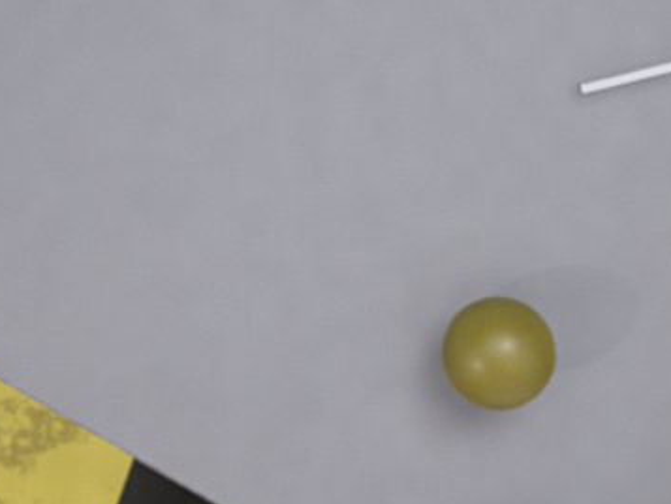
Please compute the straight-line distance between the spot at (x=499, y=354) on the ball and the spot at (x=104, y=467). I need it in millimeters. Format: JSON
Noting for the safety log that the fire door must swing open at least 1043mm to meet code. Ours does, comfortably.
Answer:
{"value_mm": 1054}
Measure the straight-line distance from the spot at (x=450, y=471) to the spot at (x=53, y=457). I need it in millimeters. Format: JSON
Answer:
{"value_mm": 1008}
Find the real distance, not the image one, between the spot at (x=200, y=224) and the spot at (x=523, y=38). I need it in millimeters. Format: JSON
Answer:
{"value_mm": 130}
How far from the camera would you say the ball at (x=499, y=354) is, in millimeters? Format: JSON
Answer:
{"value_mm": 337}
